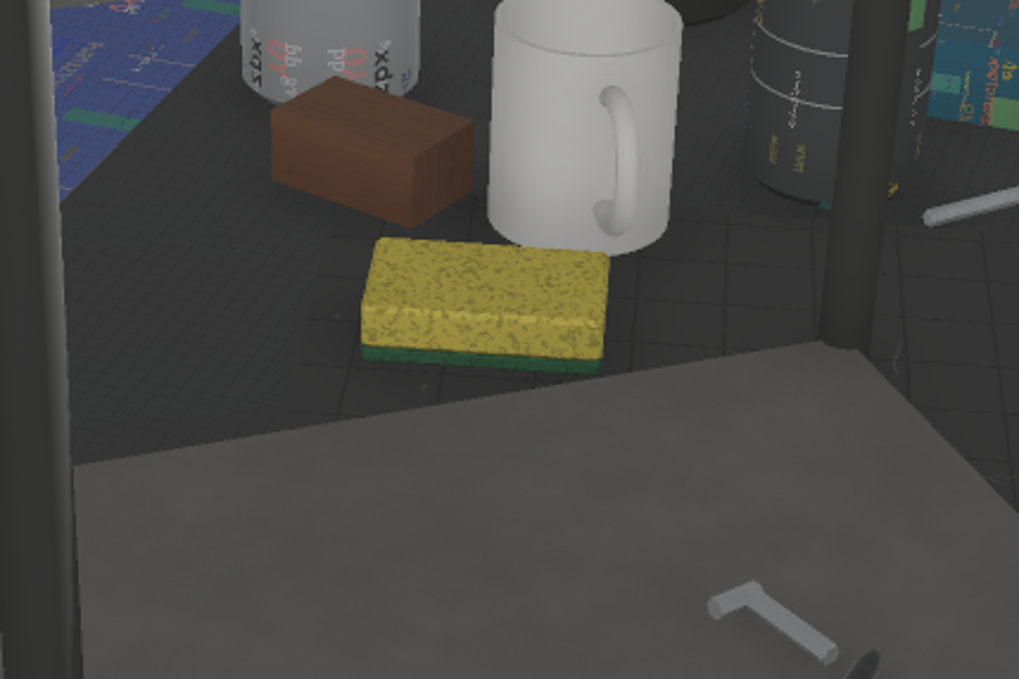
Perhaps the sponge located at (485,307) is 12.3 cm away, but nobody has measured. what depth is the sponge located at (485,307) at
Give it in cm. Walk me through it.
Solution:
Physical span ~ 9.7 cm
Edges: (365, 297), (604, 313)
Apparent span = sqrt((604 - 365)**2 + (313 - 297)**2) = 240 px
Focal length ~ 2990 px
Distance from the camera = focal length * physical span / apparent span = 2990 * 9.7 / 240 = 120.8 cm
